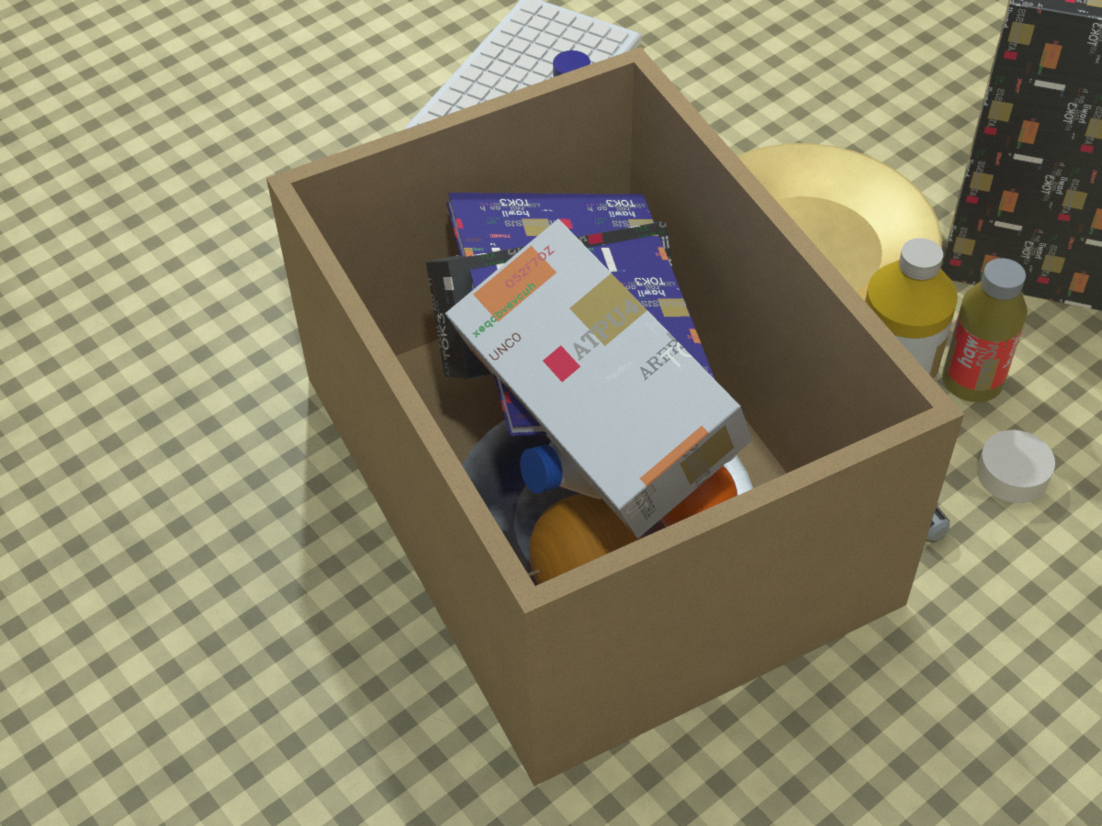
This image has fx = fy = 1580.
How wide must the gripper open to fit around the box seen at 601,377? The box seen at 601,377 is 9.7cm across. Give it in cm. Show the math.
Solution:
Real size = 9.7 cm (given)
So the width is 9.7 cm.
